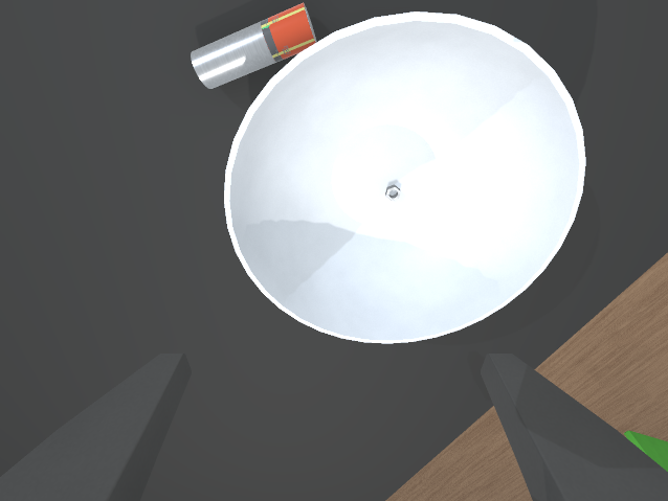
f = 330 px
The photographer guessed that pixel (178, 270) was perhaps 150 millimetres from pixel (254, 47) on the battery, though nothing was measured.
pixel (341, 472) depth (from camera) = 480 millimetres.
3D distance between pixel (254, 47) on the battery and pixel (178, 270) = 192 millimetres.
